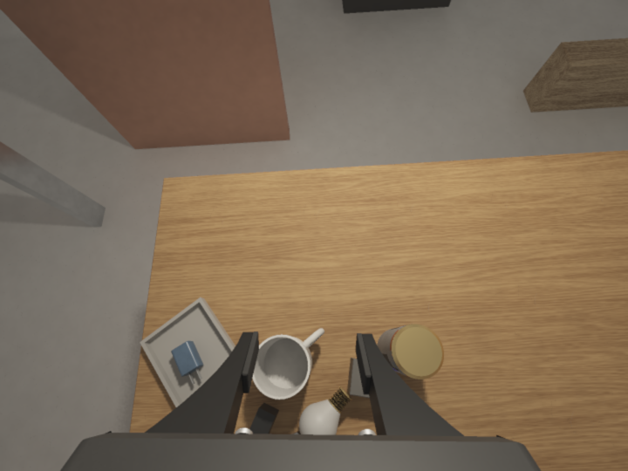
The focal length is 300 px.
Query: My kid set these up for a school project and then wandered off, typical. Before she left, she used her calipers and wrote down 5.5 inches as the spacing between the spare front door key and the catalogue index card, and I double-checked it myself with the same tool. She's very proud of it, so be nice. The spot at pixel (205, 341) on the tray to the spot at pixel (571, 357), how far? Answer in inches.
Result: 23.5
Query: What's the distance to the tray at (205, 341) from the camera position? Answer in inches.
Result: 19.9
